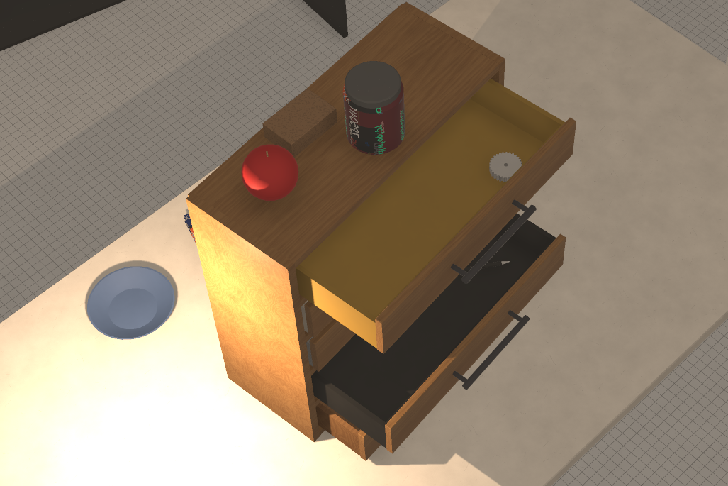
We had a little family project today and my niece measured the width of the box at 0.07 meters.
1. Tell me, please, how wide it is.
0.07 meters
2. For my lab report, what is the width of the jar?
0.09 meters
